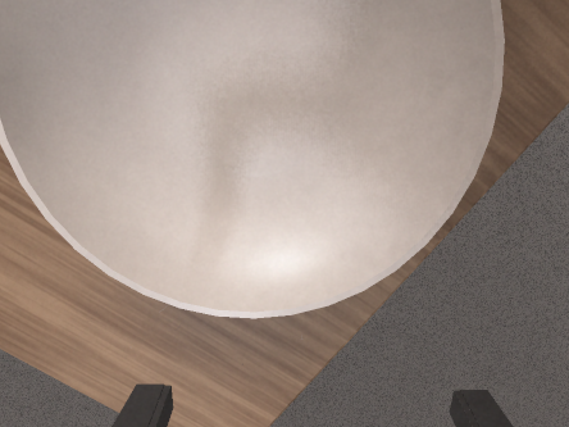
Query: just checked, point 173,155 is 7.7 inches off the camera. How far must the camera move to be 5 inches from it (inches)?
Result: 2.7
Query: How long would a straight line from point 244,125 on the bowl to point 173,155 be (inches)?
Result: 1.4
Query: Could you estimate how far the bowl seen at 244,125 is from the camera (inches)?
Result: 7.5
